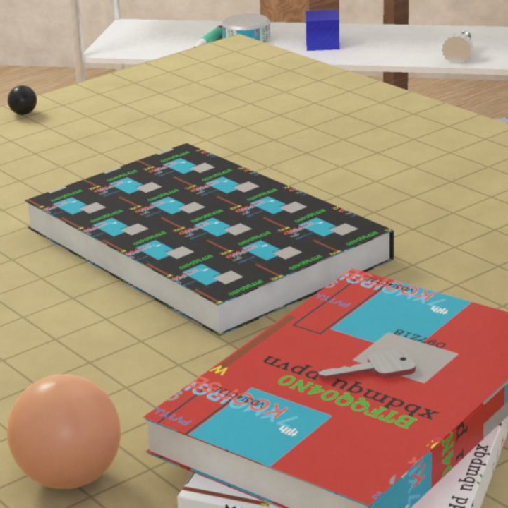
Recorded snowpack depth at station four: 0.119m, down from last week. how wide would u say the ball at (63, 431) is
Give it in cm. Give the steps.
Distance from the camera ≈ 86.5 cm
Edges: (13, 457), (114, 406)
Apparent size = √((114 − 13)² + (457 − 406)²) = 113 px
Focal length ≈ 1500 px
Real size = distance from the camera × apparent size ÷ focal length = 86.5 × 113 ÷ 1500 = 6.5 cm
